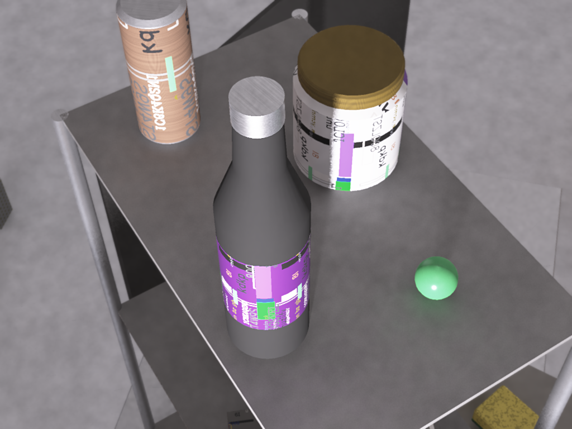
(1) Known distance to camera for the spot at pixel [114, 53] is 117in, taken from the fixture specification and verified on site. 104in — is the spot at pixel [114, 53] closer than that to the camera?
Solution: No
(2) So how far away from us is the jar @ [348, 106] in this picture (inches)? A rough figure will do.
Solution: ~29in
